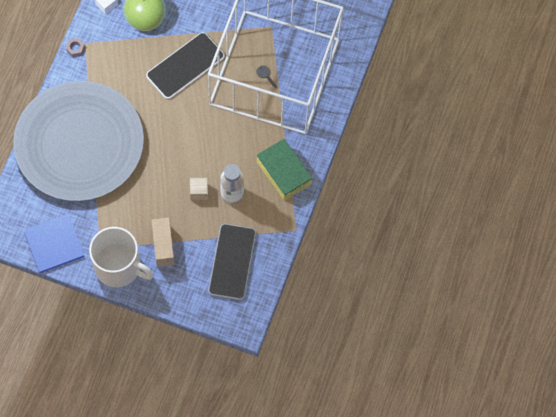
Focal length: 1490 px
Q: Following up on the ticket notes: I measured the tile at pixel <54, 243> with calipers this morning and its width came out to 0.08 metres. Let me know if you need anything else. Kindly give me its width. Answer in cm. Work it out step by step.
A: Actual size = 8.0 cm (your figure)
So the width is 8.0 cm.
